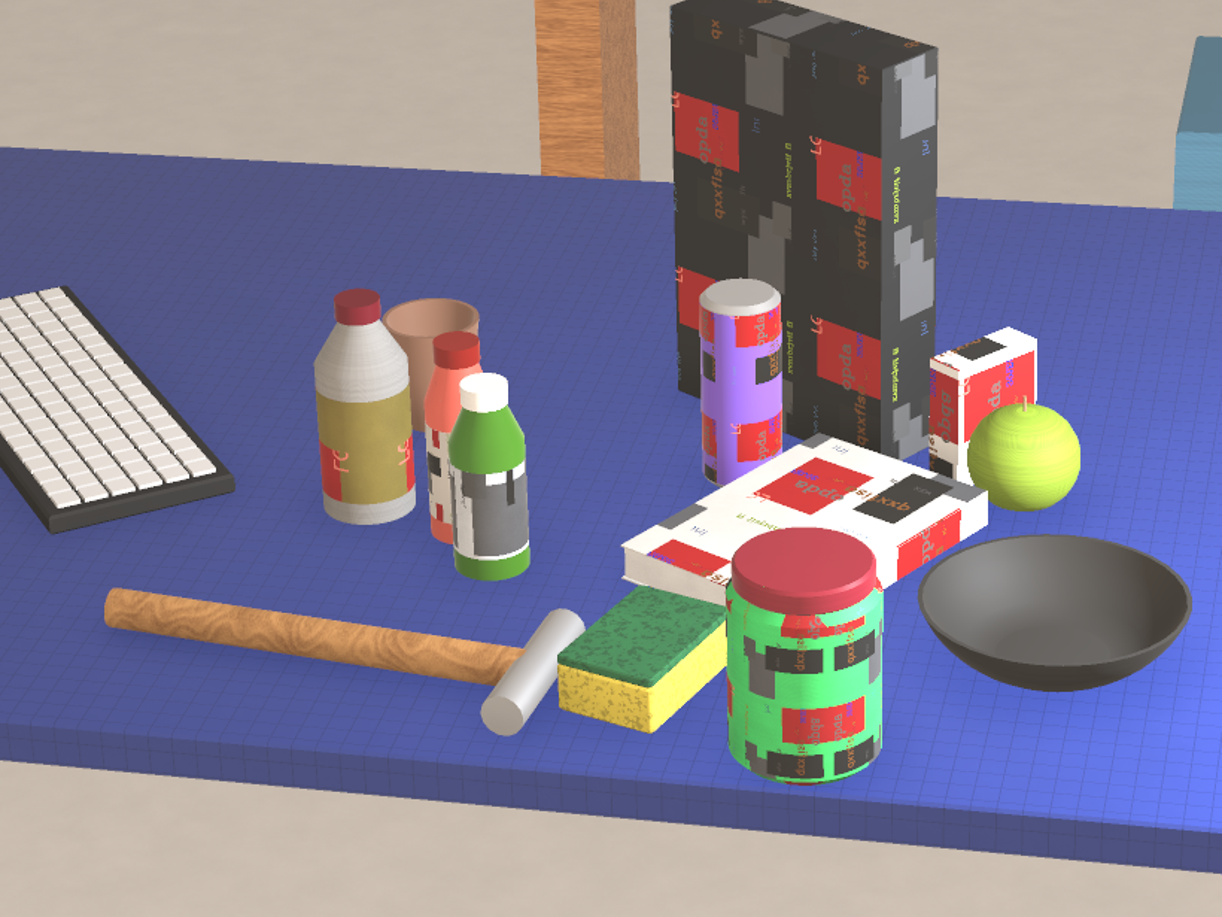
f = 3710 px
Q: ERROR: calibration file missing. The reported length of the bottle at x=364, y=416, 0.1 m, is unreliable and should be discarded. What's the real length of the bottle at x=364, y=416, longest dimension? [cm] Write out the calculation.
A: Depth: about 241.6 cm
Edge pixels: (356, 289), (370, 524)
Size in the image = sqrt((370 - 356)^2 + (524 - 289)^2) = 235 px
Actual size = depth * size in the image / focal length = 241.6 * 235 / 3710 = 15.3 cm
